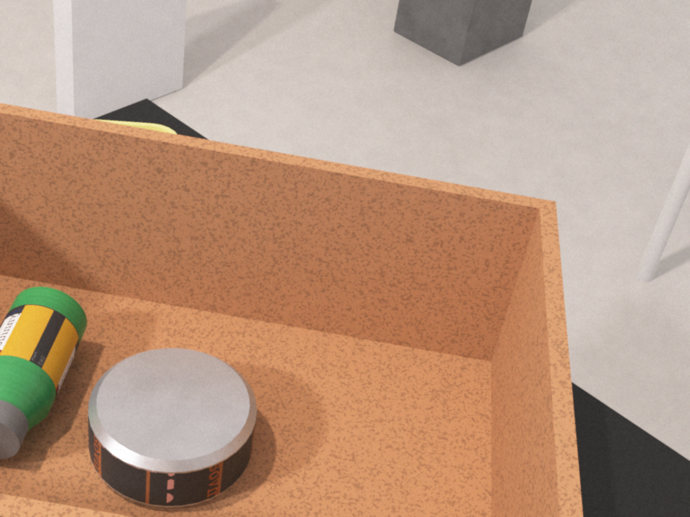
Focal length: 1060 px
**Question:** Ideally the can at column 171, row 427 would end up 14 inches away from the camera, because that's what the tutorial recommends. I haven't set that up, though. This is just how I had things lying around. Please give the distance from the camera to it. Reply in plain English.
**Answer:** 20.7 inches.

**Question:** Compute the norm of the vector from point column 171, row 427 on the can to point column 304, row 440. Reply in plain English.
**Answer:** Close to 3.3 inches.

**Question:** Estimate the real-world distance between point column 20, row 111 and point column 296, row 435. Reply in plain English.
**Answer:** Close to 9.1 inches.

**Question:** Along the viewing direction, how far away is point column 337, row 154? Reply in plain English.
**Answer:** It's about 79.5 inches away.

